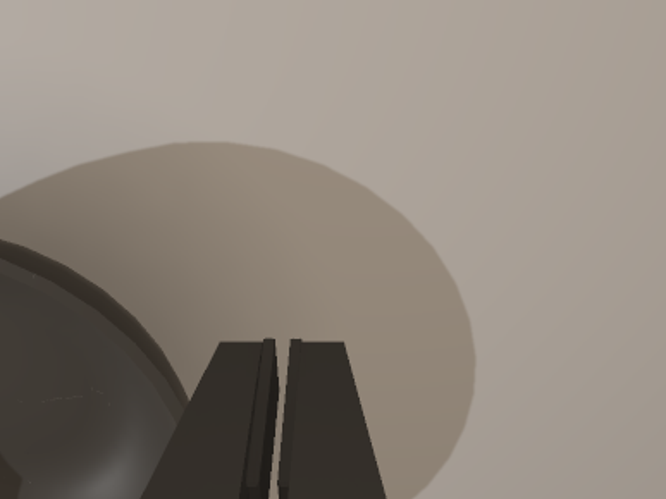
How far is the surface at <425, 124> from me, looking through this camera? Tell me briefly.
It's roughly 169 mm from the lens.
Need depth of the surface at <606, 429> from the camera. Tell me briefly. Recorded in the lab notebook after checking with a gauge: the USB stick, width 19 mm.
203 mm, roughly.
